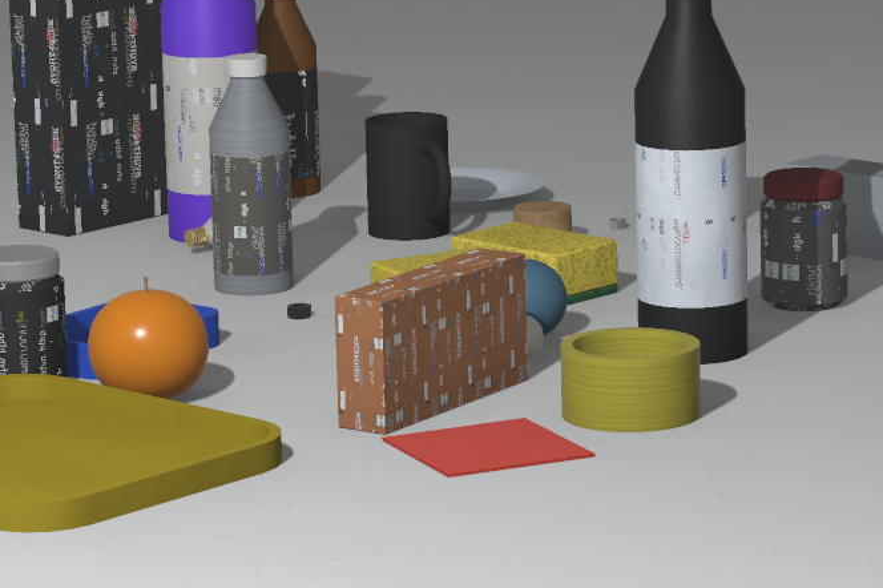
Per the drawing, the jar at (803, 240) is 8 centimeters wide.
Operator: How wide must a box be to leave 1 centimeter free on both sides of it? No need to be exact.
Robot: 10 centimeters.
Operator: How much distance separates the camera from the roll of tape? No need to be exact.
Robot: Roughly 353 centimeters.
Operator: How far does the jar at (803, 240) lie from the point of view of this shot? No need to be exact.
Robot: Roughly 393 centimeters.
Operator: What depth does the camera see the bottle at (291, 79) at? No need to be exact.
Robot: Roughly 454 centimeters.
